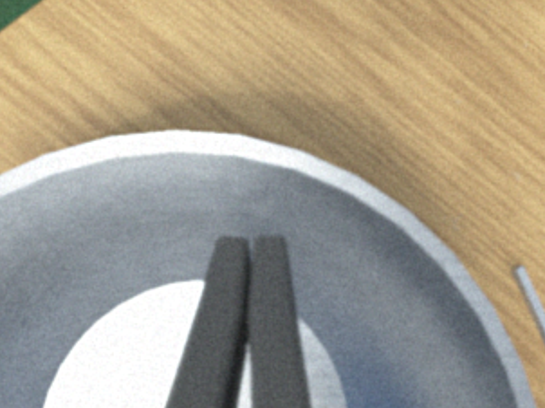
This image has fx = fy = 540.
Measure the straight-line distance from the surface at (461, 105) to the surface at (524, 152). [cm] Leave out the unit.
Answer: 2
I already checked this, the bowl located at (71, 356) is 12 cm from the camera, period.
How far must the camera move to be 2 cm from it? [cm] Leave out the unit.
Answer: 10
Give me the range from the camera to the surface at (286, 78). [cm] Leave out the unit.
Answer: 13
